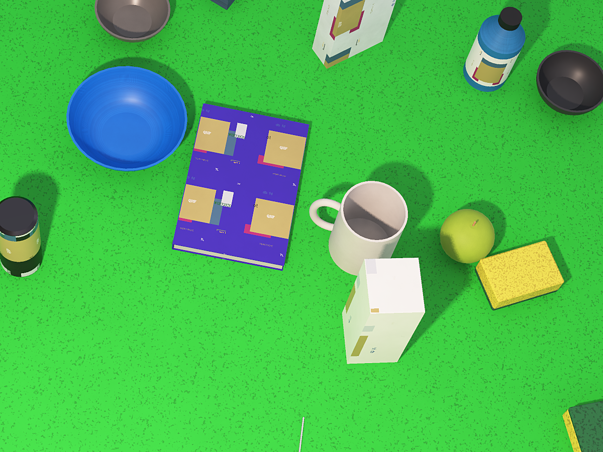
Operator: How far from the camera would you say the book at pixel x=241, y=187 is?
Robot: roughly 1.83m
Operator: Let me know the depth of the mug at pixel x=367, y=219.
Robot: roughly 1.85m
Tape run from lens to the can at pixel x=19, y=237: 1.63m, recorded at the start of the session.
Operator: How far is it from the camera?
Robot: 1.63m
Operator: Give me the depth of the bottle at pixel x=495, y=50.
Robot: roughly 1.86m
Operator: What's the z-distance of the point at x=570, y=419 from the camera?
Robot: roughly 1.73m
